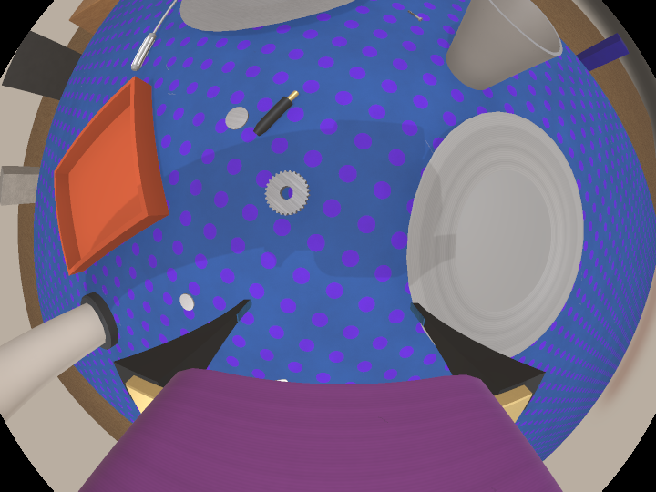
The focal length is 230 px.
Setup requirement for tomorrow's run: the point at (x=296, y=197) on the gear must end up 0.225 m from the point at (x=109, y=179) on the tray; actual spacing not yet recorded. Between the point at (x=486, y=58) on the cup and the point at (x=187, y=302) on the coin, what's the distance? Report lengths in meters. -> 0.356
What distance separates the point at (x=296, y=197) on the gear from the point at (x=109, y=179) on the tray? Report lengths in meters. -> 0.25
